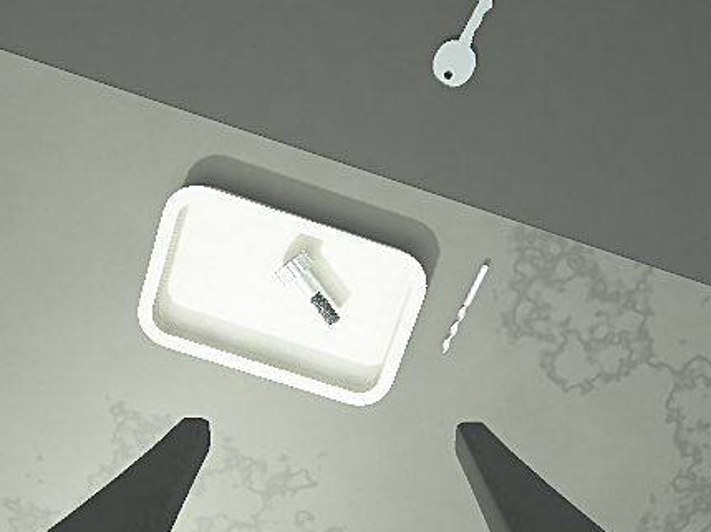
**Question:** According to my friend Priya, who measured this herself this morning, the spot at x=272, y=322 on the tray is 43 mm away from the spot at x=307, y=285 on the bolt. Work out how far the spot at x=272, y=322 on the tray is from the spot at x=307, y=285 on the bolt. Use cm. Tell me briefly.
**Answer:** According to the information above, 4.3 cm.

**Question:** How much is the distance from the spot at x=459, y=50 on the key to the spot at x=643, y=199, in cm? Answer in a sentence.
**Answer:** It comes to 16.1 cm.

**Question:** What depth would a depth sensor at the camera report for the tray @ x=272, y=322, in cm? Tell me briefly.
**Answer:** 40.1 cm from the camera.

